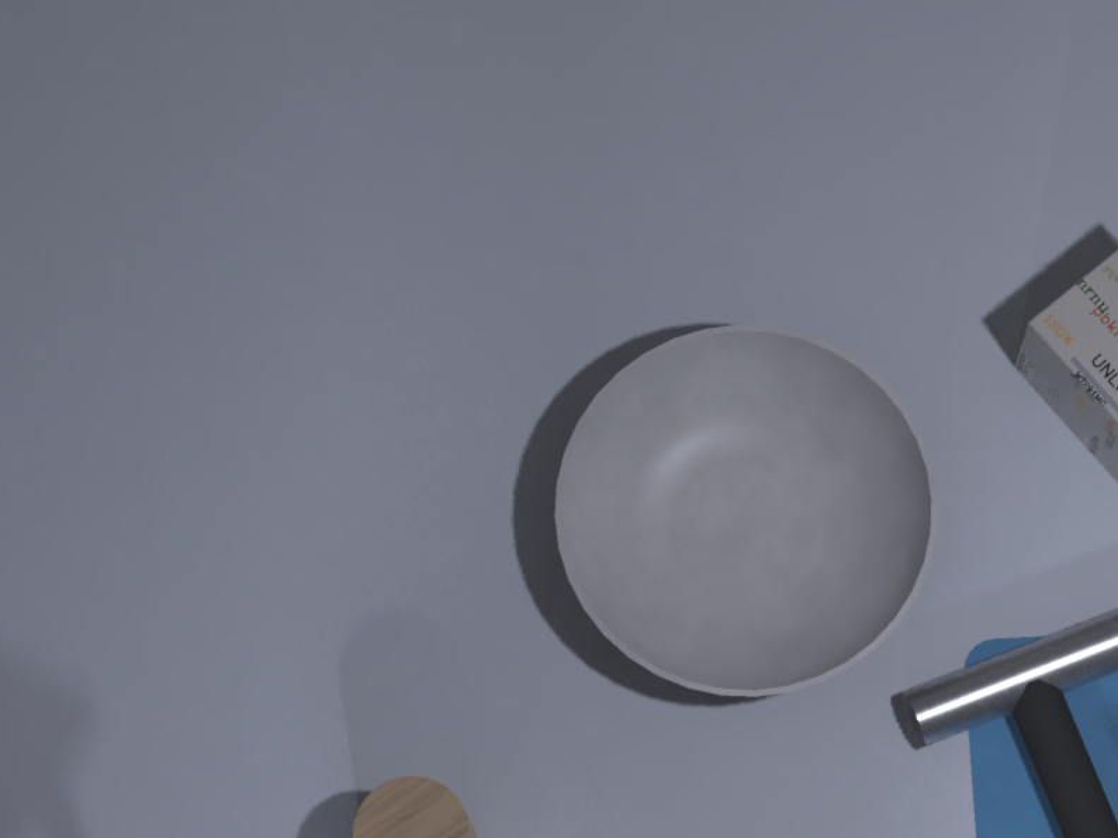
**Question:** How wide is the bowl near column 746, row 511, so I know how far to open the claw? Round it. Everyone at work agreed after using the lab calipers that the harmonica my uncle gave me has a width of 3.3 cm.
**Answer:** 17 cm

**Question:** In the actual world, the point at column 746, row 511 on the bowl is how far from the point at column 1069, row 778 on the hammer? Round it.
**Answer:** 19 cm

